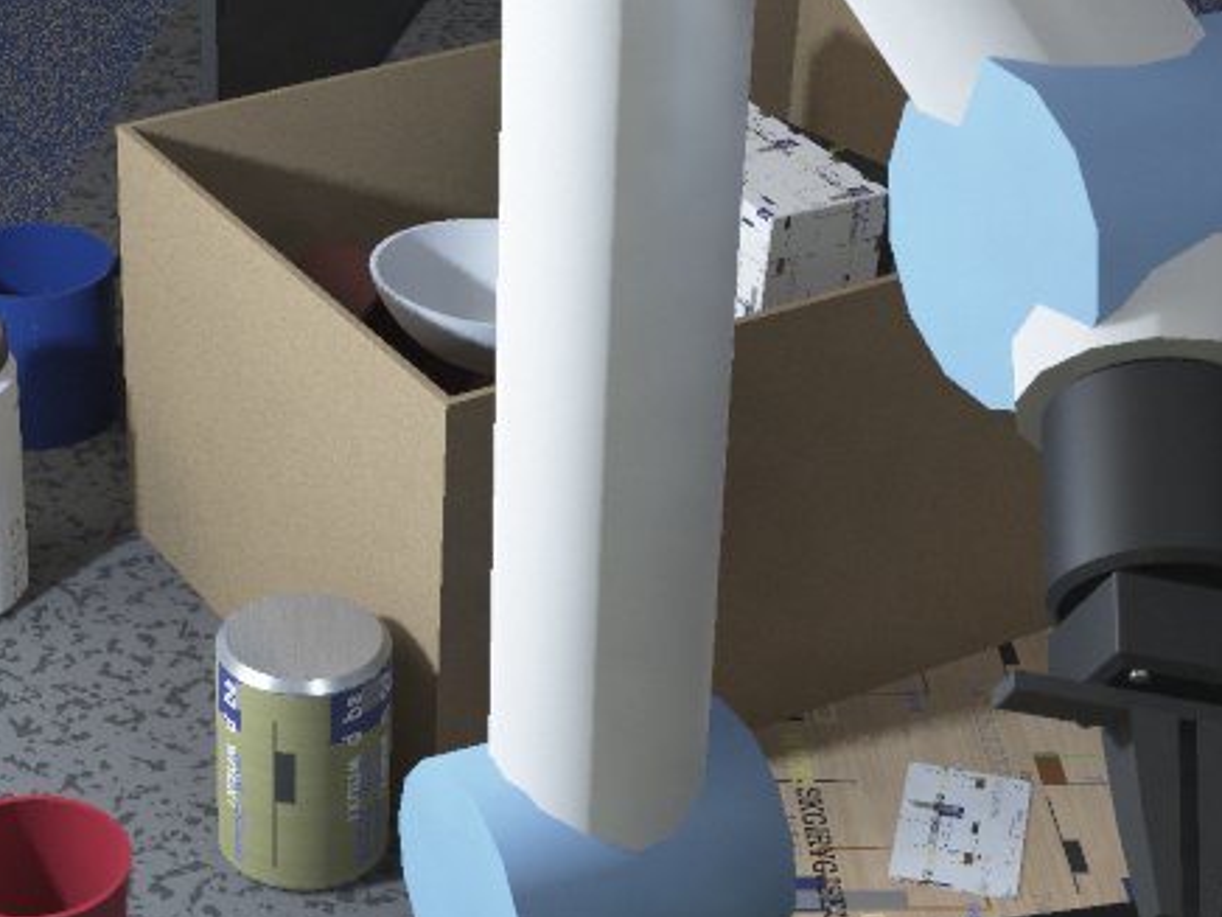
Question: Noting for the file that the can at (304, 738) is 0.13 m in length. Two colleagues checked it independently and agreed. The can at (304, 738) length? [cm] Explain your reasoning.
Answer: Actual size = 13.0 cm (from the question)
There's nothing to calculate: the length is 13.0 cm.
